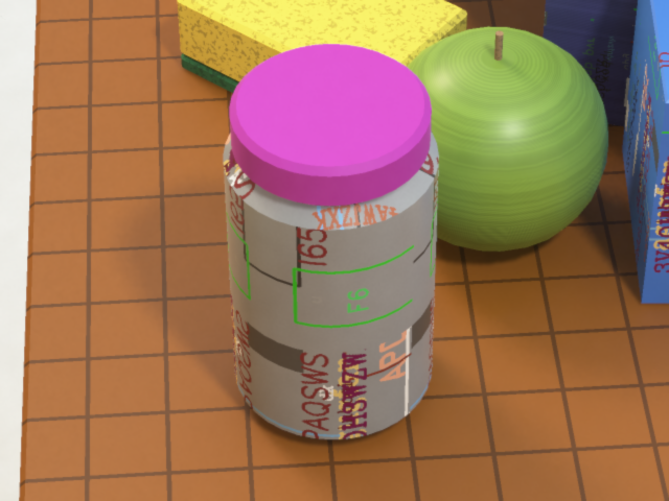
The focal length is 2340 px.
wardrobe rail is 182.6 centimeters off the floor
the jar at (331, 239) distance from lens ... 65.8 centimeters
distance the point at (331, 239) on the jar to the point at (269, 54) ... 17.3 centimeters
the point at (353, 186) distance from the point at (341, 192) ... 0.4 centimeters
